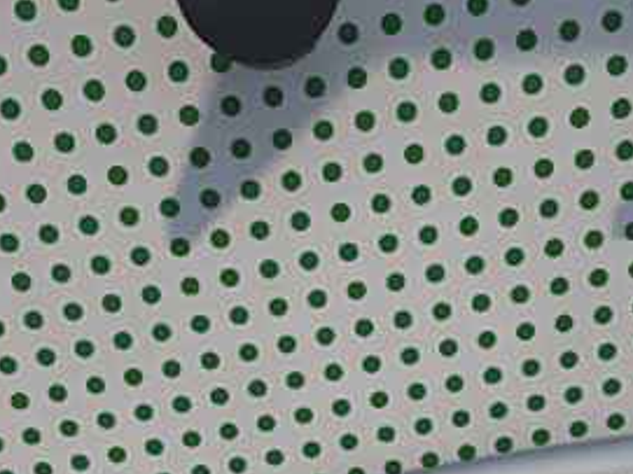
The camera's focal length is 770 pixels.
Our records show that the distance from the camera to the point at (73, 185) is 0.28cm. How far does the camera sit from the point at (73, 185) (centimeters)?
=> I think there's been a mix-up: it looks like 17.2cm, not 0.28cm.
